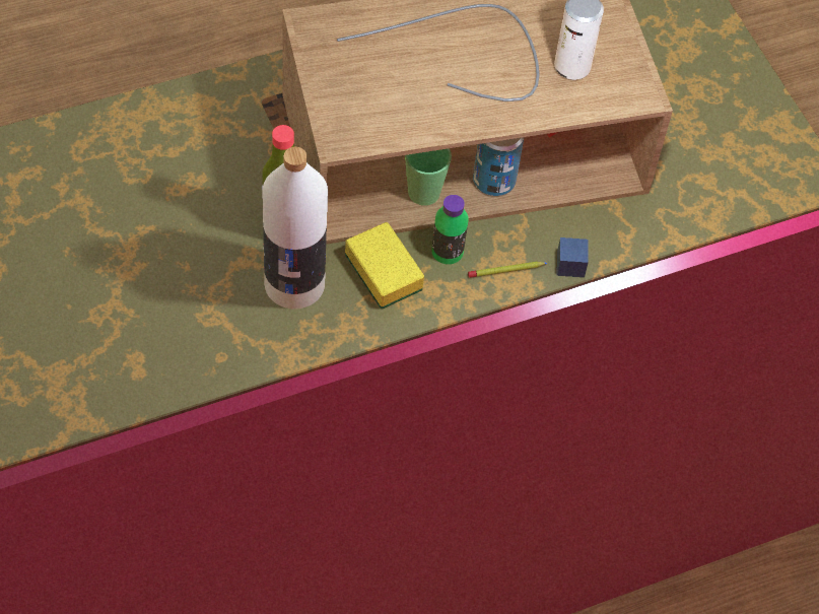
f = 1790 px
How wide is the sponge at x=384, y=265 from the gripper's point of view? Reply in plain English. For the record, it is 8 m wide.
8 m can't be right. It looks like about 8 cm.
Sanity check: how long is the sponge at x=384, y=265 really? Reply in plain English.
close to 12 cm
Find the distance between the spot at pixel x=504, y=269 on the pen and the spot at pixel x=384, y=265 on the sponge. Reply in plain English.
Roughly 18 cm.
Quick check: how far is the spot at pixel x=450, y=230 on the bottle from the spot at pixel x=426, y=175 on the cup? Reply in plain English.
Close to 9 cm.
